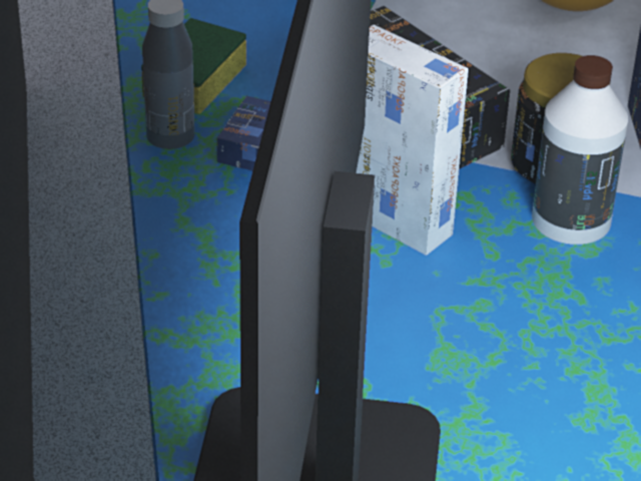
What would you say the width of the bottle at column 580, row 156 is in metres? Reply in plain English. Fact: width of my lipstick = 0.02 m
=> I'd estimate 0.07 m.
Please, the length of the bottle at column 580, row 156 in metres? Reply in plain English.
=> Around 0.16 m, longest side.
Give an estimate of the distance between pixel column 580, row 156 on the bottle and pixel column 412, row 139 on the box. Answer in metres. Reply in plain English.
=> It's about 0.14 m.
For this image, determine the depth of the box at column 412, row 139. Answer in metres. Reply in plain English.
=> Around 1.39 m.
